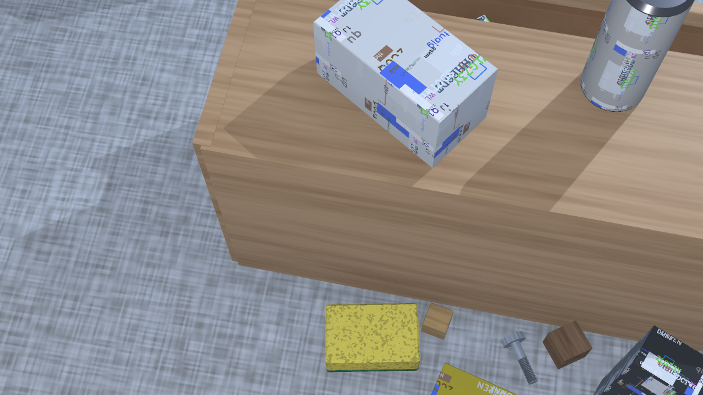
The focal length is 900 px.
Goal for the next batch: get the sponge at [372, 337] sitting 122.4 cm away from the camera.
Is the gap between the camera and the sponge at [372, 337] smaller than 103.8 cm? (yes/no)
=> Yes
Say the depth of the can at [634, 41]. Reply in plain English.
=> Depth: 65.3 cm.
